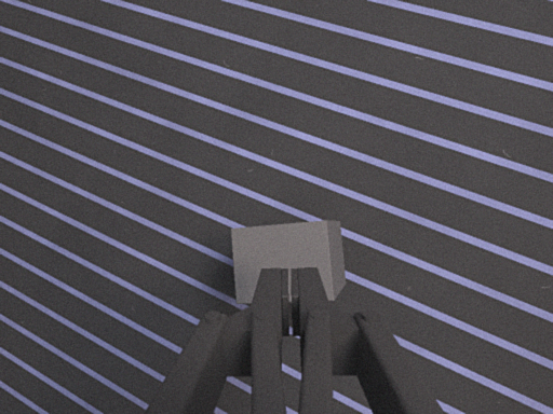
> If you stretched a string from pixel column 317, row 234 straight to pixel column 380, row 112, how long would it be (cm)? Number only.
10.8
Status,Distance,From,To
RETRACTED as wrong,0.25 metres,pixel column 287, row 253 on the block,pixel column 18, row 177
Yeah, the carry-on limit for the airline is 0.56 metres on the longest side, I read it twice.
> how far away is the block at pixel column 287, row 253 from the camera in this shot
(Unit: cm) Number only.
21.8
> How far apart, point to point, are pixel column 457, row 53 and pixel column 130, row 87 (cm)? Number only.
24.2
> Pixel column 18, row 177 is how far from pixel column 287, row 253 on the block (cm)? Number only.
27
